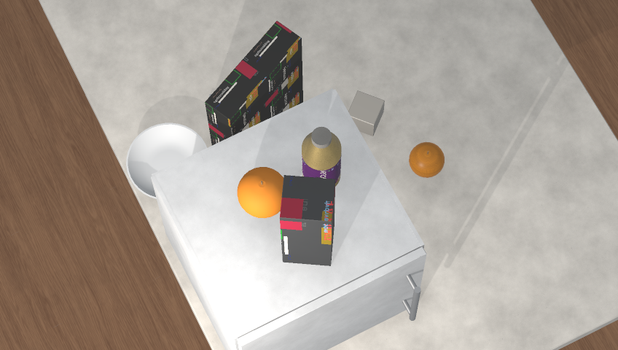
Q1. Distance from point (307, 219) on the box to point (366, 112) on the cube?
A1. It comes to 56 cm.

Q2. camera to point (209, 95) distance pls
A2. Roughly 291 cm.

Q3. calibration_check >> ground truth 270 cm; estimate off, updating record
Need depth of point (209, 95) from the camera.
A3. According to the information above, 270 cm.

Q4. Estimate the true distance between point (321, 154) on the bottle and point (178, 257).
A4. I get 42 cm.

